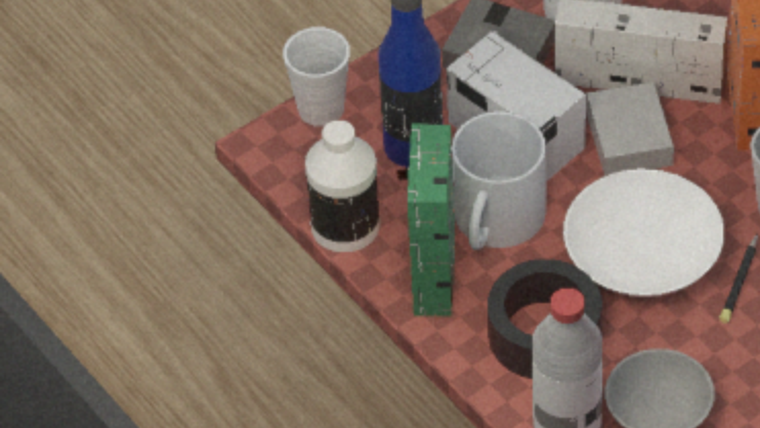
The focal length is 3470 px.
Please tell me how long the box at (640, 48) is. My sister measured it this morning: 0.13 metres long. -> 0.13 metres.
